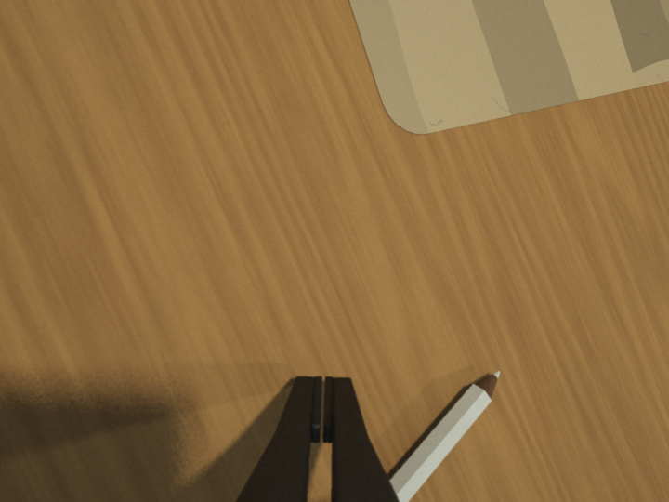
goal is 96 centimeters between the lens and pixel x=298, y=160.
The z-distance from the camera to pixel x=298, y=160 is 13 centimeters.
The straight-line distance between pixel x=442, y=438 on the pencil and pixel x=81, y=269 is 11 centimeters.
